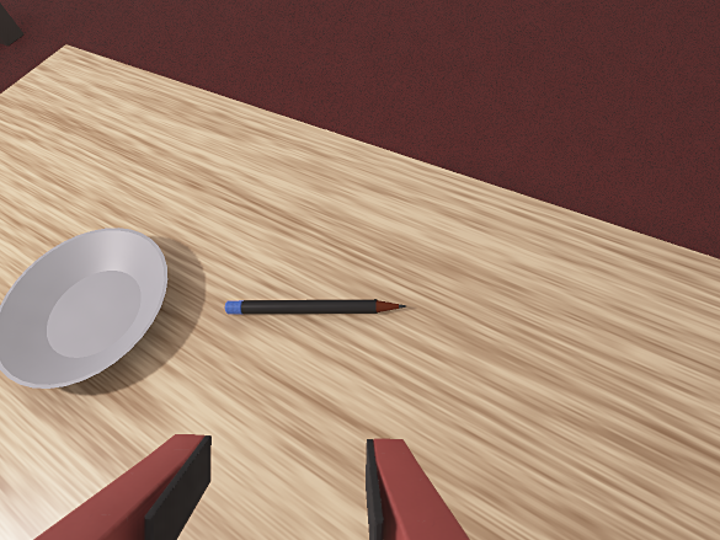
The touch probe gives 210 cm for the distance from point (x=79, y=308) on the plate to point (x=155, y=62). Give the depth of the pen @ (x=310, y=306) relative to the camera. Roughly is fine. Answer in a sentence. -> In camera coordinates, the pen @ (x=310, y=306) has a depth of 34 cm.
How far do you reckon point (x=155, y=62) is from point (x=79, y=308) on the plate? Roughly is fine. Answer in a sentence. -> Measured point to point, point (x=79, y=308) on the plate and point (x=155, y=62) are 210 cm apart.
